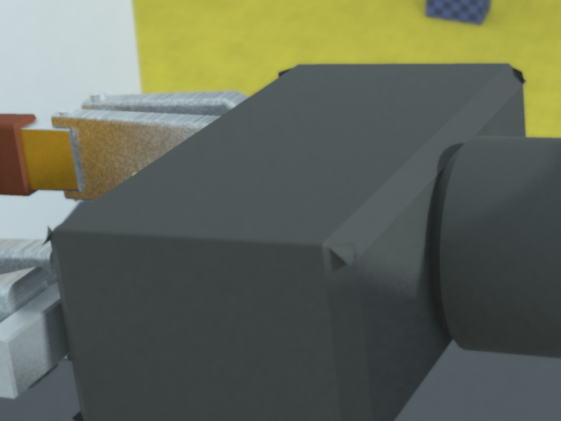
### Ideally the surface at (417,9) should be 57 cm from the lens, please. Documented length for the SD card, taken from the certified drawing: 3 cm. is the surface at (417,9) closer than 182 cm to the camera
no

